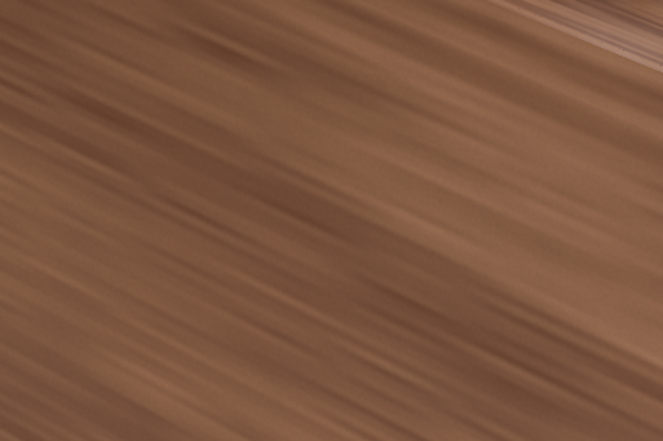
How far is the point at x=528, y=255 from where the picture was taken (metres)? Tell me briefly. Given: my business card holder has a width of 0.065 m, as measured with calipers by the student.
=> Approximately 0.551 m.
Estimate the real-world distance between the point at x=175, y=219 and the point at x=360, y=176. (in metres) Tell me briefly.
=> Close to 0.056 m.
